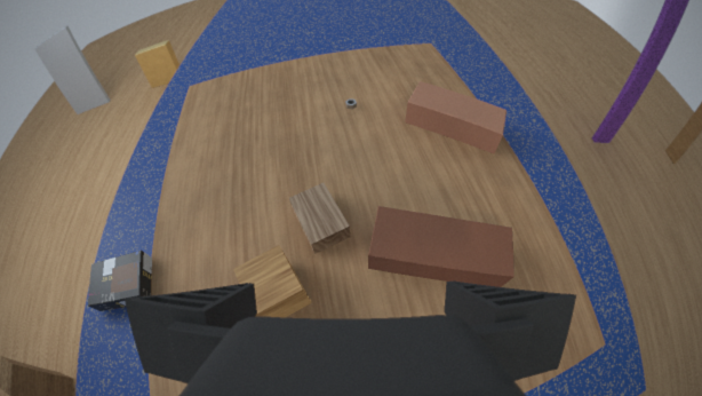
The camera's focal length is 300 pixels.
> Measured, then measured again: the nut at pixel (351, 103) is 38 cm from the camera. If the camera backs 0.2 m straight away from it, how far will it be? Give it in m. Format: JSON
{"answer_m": 0.58}
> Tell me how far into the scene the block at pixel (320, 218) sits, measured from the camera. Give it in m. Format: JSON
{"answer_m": 0.262}
